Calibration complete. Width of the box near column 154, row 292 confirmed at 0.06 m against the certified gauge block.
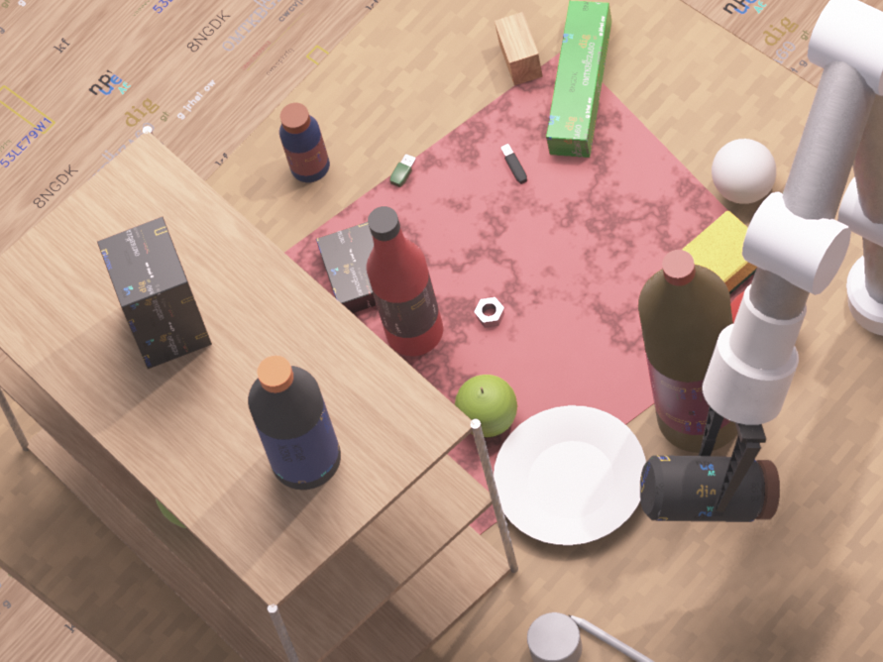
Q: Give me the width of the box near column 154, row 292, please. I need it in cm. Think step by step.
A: Actual span ≈ 6.0 cm (from the question)
There's nothing to calculate: the width is 6.0 cm.
